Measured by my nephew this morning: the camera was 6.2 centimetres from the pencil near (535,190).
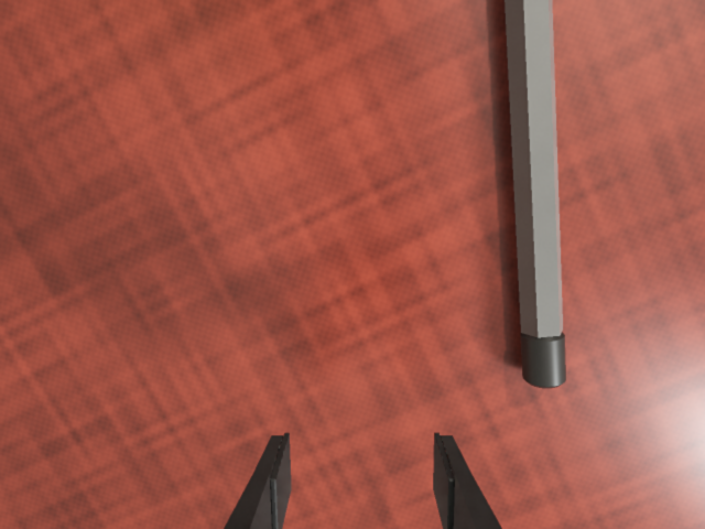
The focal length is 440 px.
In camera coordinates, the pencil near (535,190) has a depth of 6.2 centimetres.
